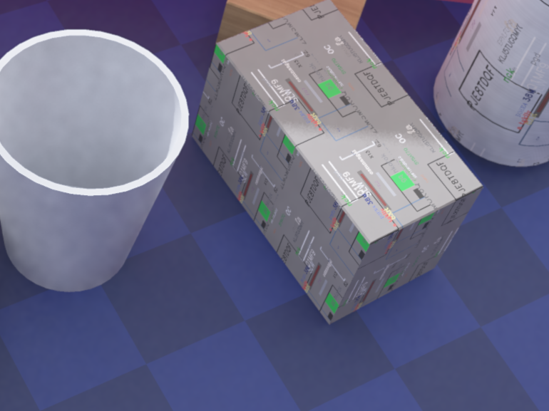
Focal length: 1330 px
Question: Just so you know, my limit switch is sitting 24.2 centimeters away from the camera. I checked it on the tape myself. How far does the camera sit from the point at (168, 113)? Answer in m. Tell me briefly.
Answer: Close to 0.578 meters.

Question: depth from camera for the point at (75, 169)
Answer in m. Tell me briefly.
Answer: Around 0.64 meters.

